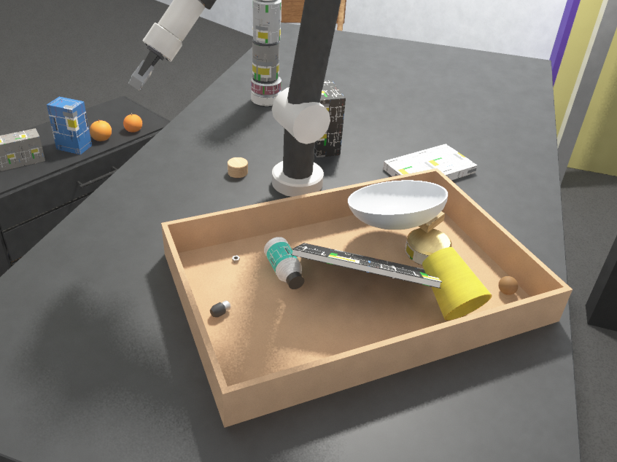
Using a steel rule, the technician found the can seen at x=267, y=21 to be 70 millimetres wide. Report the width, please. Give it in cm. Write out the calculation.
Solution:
True size = 7.0 cm, as given
So the width is 7.0 cm.
